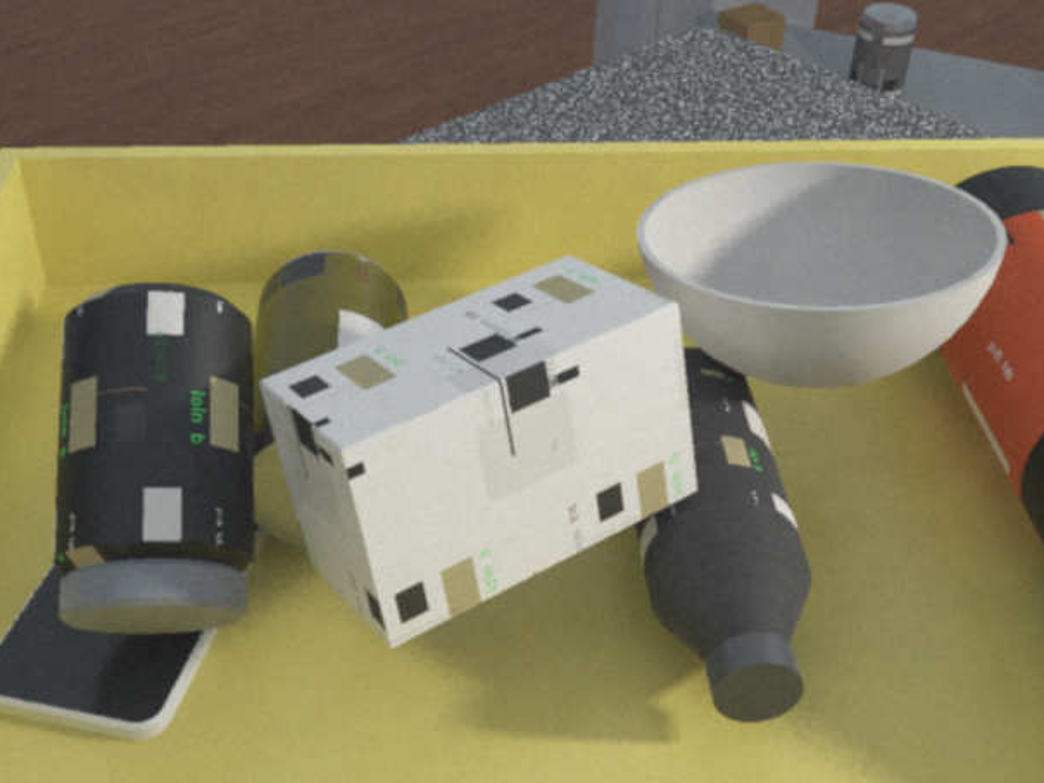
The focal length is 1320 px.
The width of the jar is 6.4 centimetres.
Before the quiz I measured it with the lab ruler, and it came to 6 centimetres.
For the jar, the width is 6 centimetres.
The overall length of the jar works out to 11.1 centimetres.
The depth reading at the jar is 40.2 centimetres.
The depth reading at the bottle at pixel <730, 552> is 42 centimetres.
